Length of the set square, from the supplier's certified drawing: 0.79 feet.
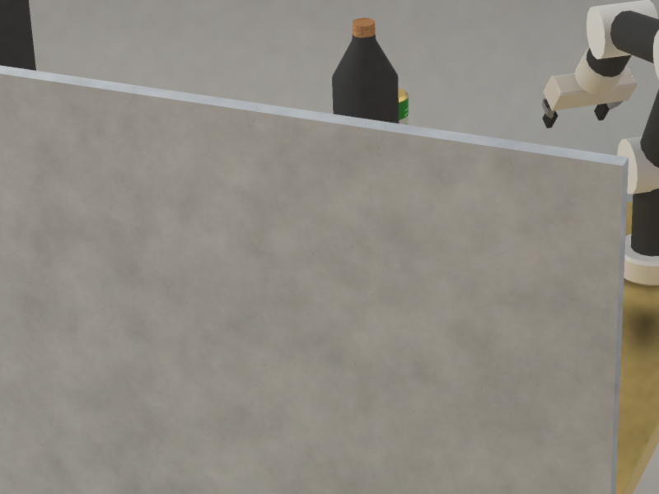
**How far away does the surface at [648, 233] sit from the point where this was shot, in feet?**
Roughly 8.7 feet

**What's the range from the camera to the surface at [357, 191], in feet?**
Roughly 7 feet

